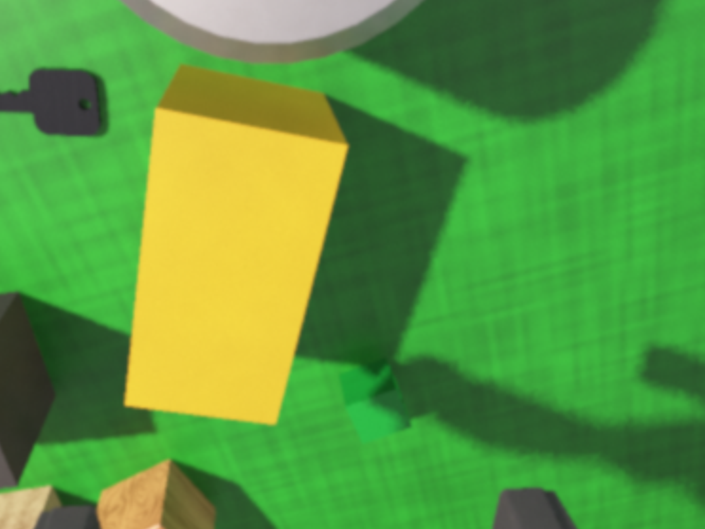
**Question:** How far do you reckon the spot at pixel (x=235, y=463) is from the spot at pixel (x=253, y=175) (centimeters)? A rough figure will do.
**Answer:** 18 centimetres

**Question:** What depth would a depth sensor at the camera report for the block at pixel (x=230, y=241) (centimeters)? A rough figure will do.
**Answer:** 17 centimetres

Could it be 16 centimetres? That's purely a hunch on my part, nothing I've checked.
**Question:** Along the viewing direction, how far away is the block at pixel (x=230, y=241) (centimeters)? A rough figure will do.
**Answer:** 17 centimetres

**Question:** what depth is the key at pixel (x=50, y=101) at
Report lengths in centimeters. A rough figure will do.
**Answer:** 20 centimetres

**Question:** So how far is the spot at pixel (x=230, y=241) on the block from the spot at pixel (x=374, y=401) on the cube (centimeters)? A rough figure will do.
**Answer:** 11 centimetres

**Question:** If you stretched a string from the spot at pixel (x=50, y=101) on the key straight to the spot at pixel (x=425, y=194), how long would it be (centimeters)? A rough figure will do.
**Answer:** 14 centimetres

